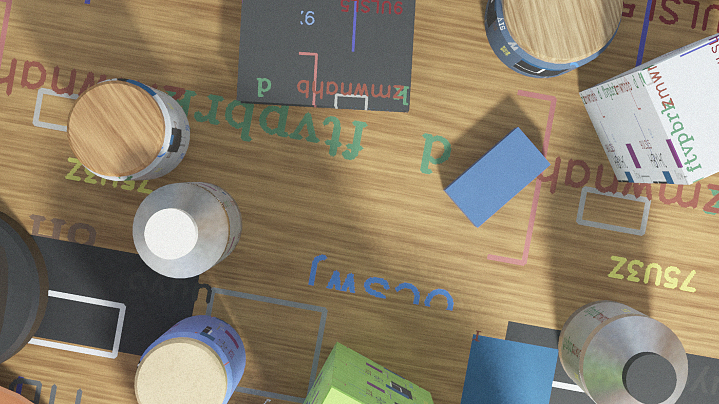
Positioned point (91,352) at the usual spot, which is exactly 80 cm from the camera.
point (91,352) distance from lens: 80 cm
